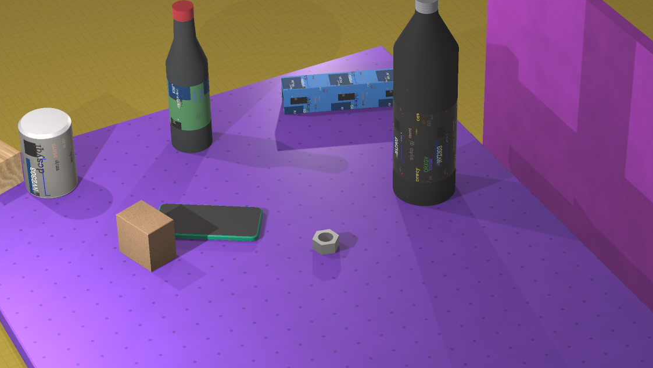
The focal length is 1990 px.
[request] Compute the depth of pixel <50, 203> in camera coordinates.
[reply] Its depth is about 9.2 ft.
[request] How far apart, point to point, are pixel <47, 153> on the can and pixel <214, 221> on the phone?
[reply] About 0.8 ft, straight-line.
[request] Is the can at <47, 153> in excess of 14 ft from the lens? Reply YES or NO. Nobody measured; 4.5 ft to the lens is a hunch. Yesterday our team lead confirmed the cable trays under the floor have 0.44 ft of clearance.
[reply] NO
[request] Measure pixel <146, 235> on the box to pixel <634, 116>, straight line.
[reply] 2.4 ft
